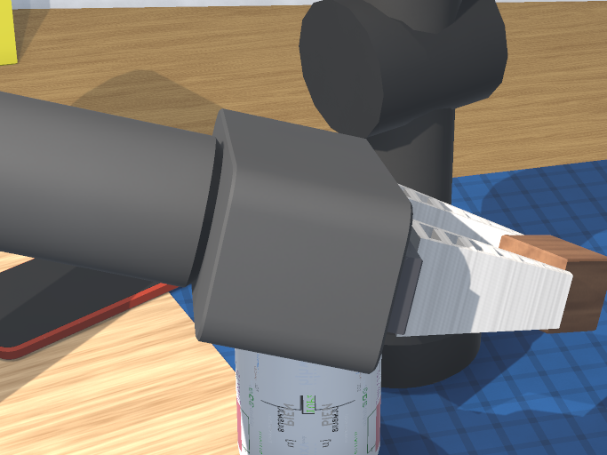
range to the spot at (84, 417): 906 mm
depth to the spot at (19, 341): 953 mm
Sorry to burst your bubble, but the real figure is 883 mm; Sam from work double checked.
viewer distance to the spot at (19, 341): 883 mm
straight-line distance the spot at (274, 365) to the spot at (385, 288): 306 mm
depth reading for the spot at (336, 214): 446 mm
